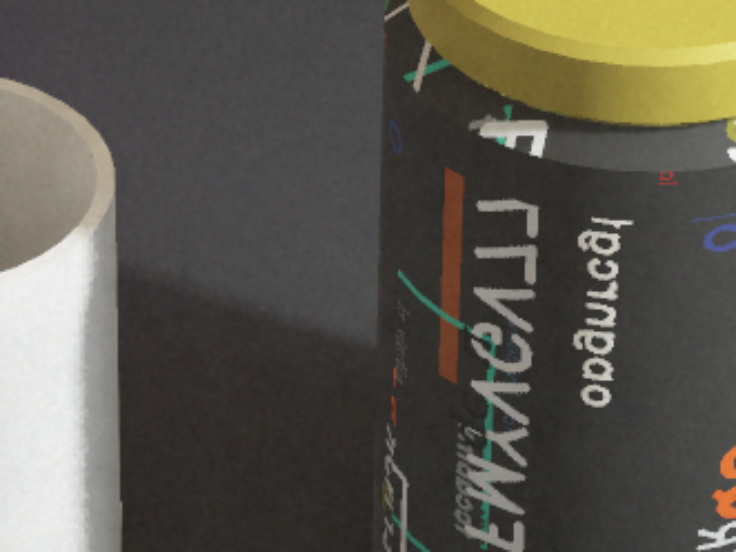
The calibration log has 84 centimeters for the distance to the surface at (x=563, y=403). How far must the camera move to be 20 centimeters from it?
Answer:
64 centimeters
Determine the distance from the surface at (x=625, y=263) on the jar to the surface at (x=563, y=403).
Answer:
3.1 centimeters
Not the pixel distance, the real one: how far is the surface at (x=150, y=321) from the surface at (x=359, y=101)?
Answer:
8.6 centimeters
